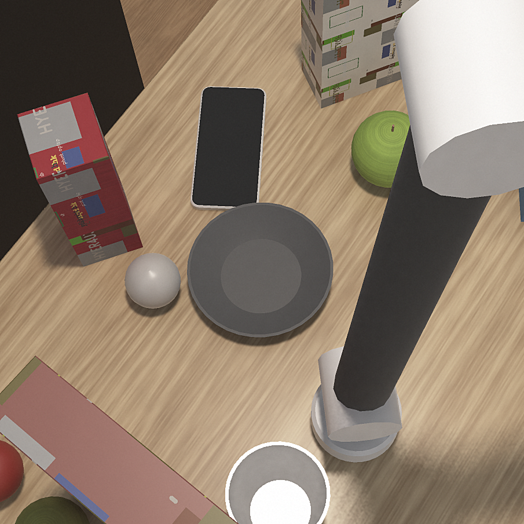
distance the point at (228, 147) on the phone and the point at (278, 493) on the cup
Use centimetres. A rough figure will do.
Approx. 38 centimetres.
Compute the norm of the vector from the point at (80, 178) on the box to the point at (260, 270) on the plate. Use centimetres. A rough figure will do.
Approx. 23 centimetres.
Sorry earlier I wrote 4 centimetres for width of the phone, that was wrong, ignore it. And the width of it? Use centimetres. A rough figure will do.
Approx. 7 centimetres.
